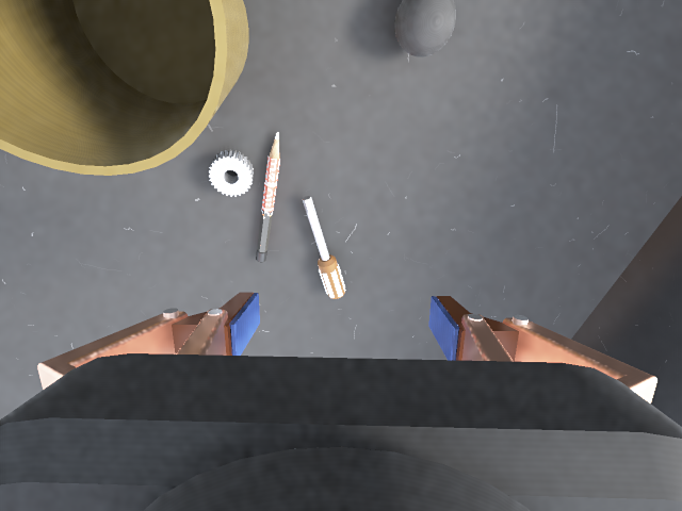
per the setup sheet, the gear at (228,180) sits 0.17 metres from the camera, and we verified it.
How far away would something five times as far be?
That would be 0.85 metres.

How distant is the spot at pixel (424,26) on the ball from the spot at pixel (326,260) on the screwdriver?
0.134 metres

